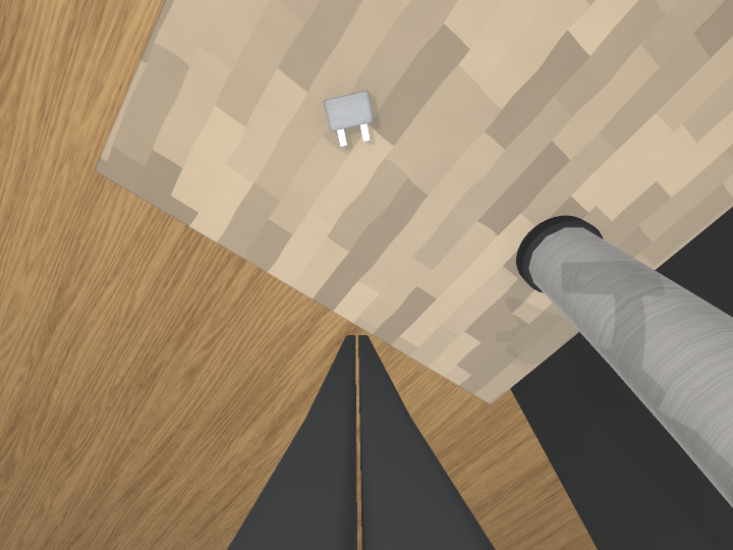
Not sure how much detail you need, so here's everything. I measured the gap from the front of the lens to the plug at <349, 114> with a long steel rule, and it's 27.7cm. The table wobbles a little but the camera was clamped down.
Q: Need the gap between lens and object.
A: 27.7cm.
